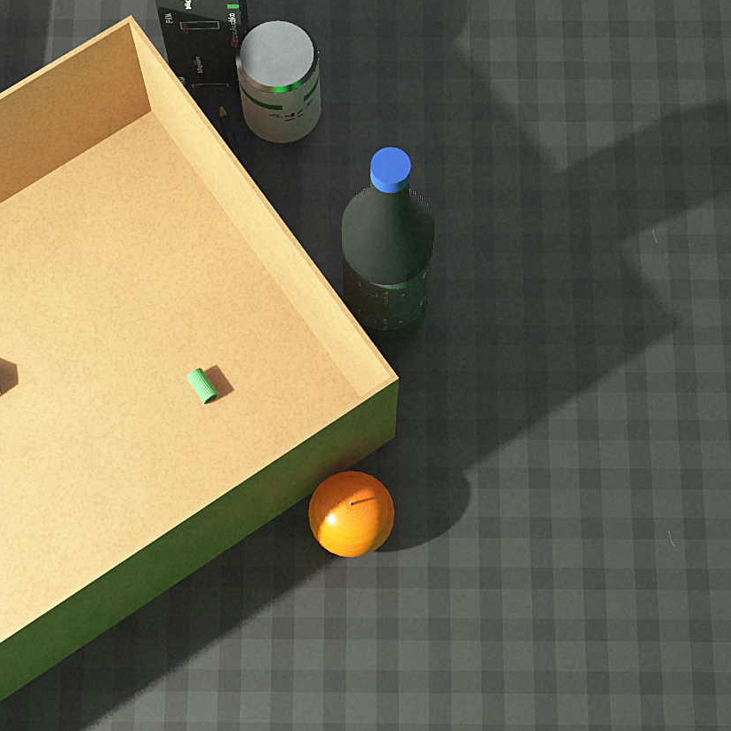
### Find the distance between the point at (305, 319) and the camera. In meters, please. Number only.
1.55

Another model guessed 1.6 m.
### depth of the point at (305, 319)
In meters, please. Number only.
1.55

